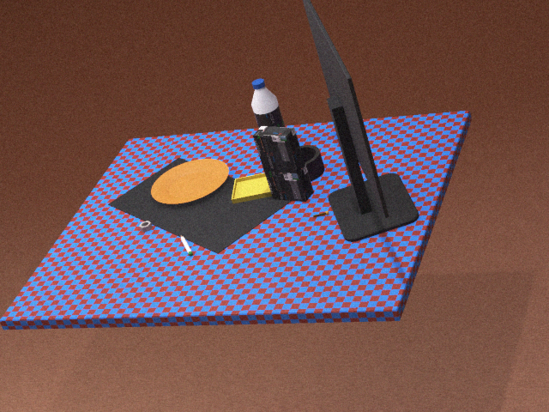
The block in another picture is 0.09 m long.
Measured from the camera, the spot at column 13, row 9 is 6.58 m away.
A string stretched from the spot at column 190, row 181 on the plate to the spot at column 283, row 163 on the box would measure 0.35 m.
